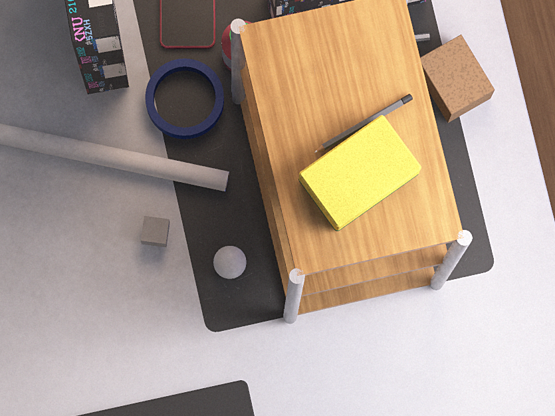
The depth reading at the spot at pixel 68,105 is 3.01 m.
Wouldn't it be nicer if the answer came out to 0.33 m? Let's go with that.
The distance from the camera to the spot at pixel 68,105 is 3.01 m.
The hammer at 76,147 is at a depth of 2.97 m.
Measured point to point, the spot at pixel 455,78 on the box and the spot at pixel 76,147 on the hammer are 0.47 m apart.
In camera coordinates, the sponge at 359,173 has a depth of 2.58 m.
